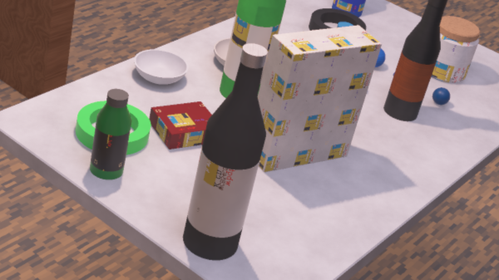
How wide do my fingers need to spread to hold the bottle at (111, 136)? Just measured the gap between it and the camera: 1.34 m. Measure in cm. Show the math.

Depth = 134.0 cm (your figure)
Edges: (95, 131), (129, 136)
Span in pixels = sqrt((129 - 95)**2 + (136 - 131)**2) = 34 px
Focal length ~ 950 px
Physical span = depth * span in pixels / focal length = 134.0 * 34 / 950 = 4.8 cm
